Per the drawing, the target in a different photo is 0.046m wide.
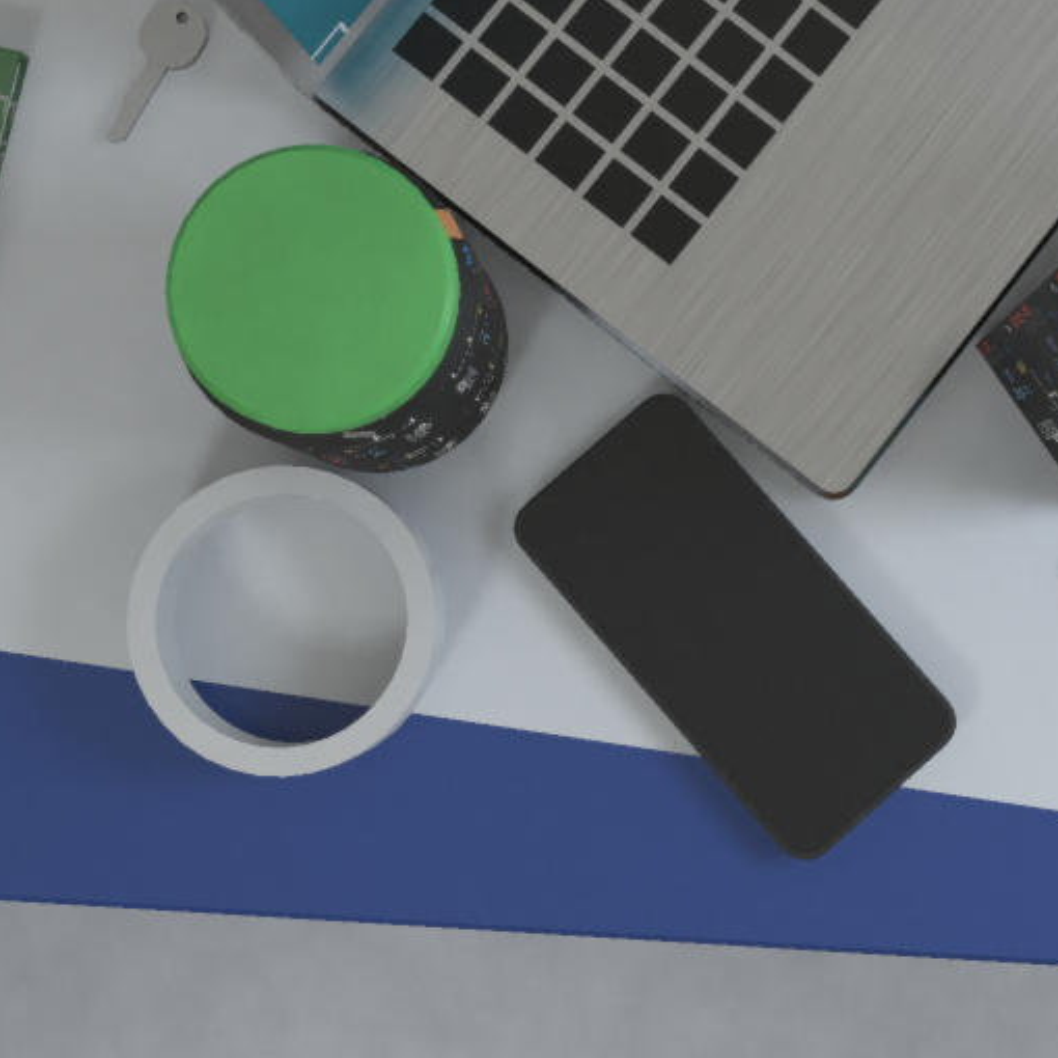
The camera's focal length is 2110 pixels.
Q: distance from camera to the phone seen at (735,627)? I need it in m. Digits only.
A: 0.649
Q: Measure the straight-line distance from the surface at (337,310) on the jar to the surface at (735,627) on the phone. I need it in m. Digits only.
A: 0.178
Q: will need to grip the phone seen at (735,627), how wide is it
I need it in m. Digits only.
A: 0.067
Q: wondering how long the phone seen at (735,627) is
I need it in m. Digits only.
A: 0.14
